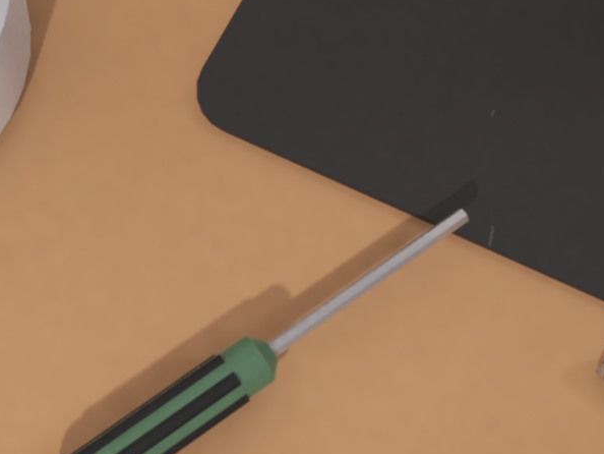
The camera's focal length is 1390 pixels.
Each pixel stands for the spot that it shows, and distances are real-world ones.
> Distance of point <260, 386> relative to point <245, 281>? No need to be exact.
1 in
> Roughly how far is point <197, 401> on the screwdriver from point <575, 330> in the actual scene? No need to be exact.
3 in
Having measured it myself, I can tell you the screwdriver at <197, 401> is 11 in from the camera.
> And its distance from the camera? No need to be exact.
11 in
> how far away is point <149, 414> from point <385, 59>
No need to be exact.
4 in
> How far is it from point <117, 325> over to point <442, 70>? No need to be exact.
4 in
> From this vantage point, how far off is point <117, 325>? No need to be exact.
12 in
